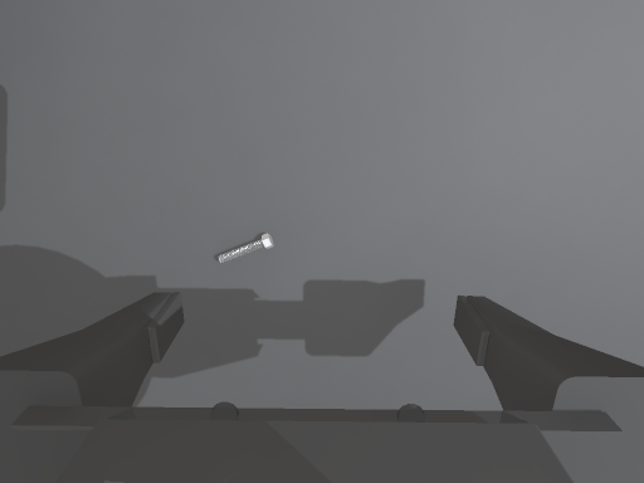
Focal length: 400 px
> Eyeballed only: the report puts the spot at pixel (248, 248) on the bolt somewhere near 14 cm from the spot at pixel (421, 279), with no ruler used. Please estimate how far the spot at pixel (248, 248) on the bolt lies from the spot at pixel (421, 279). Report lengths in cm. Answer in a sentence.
A straight line from the spot at pixel (248, 248) on the bolt to the spot at pixel (421, 279) would be 6.4 cm long.
